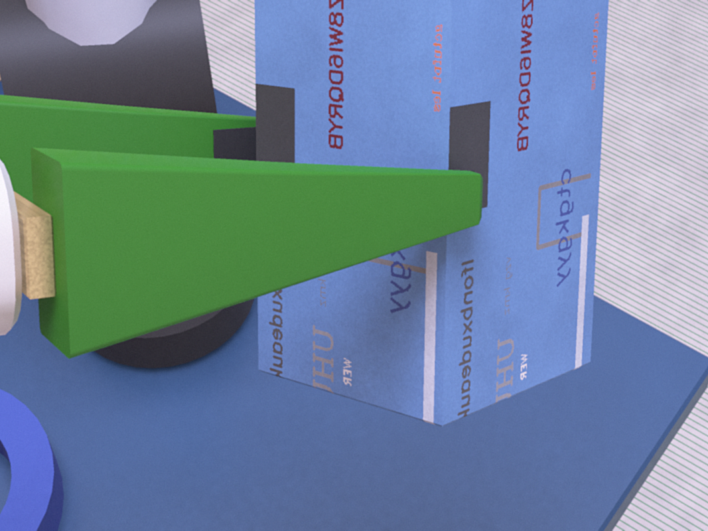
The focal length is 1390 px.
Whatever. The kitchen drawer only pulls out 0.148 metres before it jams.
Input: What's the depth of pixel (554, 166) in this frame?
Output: 0.374 metres.
